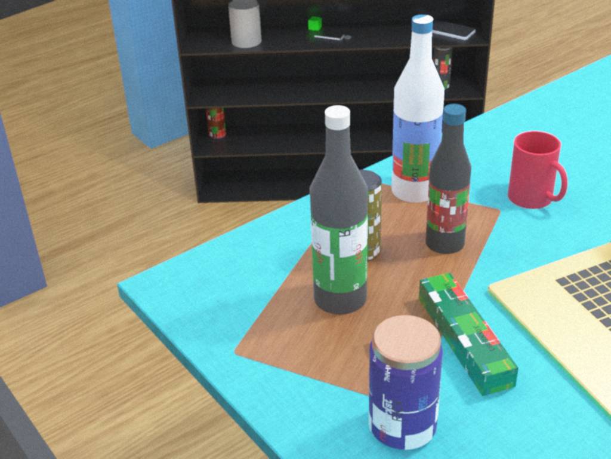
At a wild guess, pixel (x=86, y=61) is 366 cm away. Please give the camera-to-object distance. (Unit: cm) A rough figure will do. 365 cm.
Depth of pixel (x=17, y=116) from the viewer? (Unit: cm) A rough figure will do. 330 cm.
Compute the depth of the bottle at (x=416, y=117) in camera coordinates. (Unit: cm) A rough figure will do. 138 cm.
